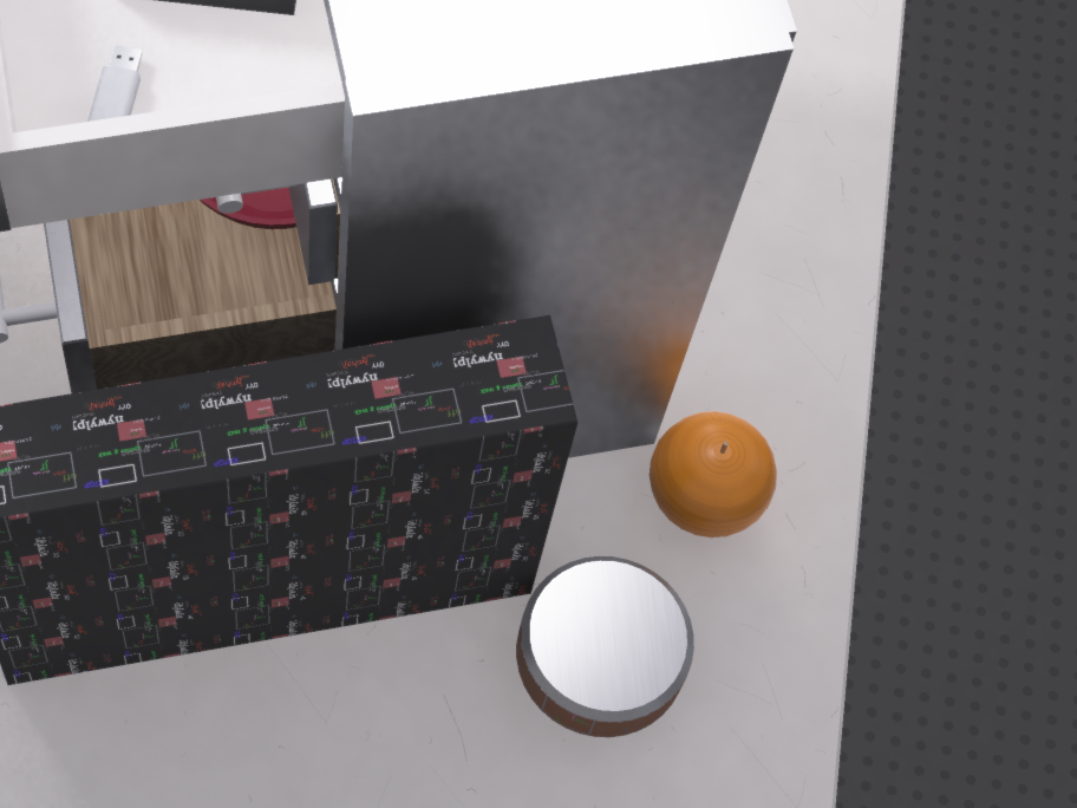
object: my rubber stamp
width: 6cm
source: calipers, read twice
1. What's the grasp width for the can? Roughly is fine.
8cm.
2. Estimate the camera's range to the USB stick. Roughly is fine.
96cm.
